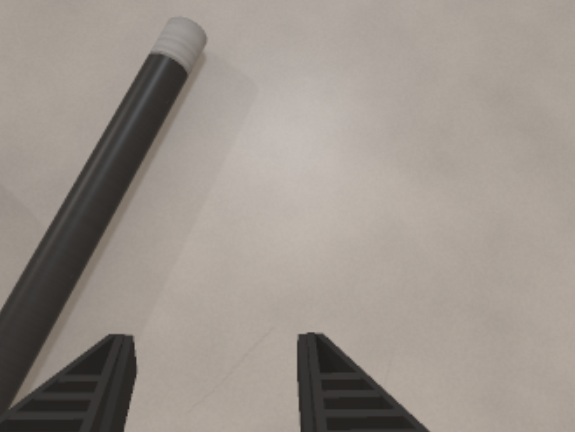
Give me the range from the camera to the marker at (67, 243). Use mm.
169
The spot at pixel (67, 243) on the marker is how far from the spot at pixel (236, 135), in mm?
57
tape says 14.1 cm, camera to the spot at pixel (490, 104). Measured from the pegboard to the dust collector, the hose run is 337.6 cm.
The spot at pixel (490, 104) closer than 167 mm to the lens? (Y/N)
Y
